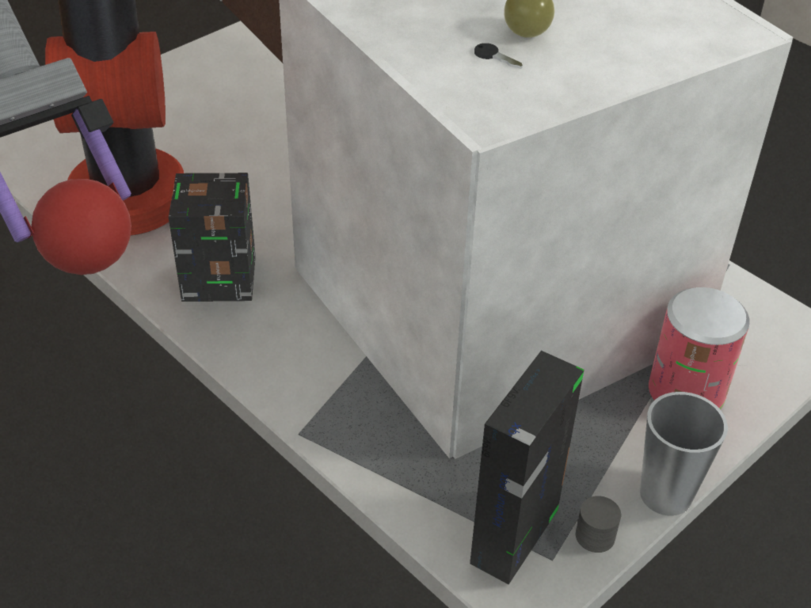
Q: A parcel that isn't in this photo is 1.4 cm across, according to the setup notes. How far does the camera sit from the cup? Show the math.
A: Actual size ≈ 5.8 cm
Endpoints: (645, 437), (708, 469)
Size in the image = √((708 − 645)² + (469 − 437)²) = 71 px
Focal length ≈ 1150 px
Distance from the camera = focal length × actual size ÷ size in the image = 1150 × 5.8 ÷ 71 = 93.9 cm
